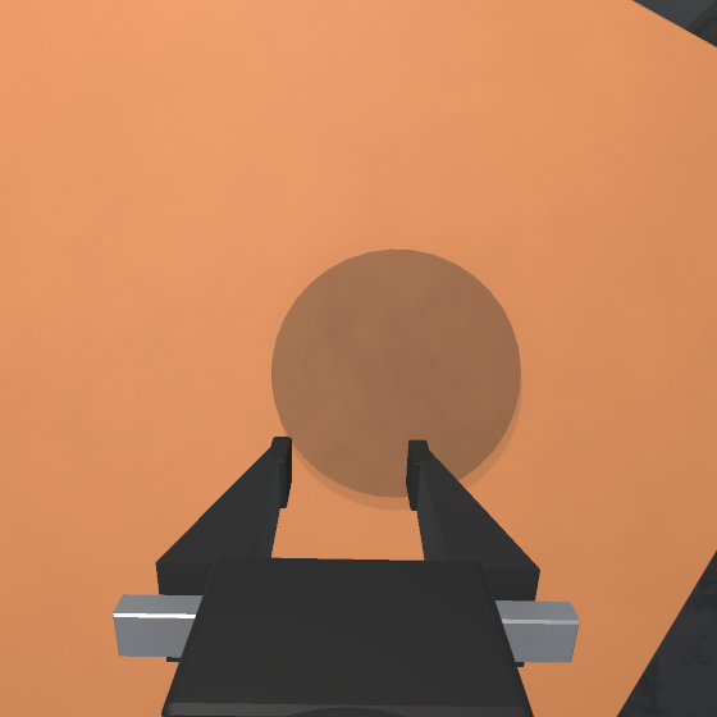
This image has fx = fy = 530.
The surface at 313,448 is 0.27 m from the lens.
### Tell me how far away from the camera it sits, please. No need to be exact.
0.27 m.

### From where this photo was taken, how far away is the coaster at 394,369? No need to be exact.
0.27 m.

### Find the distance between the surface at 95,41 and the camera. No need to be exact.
0.26 m.

